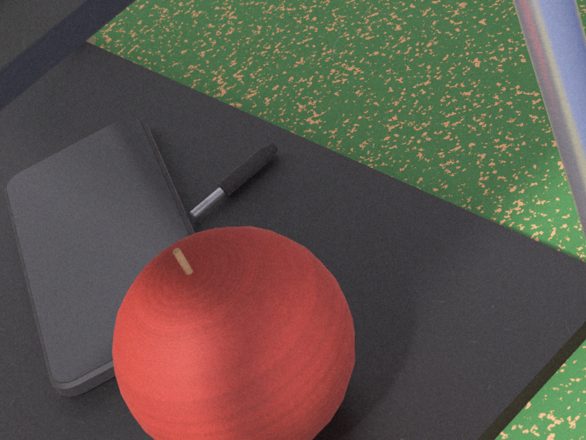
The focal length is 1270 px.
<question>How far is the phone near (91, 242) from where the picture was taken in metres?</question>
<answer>approx. 0.552 m</answer>
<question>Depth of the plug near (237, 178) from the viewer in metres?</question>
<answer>approx. 0.55 m</answer>
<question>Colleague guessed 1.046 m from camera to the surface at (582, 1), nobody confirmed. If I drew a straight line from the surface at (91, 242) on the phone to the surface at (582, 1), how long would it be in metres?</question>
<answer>approx. 0.244 m</answer>
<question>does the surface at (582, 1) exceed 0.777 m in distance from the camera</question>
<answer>nope</answer>
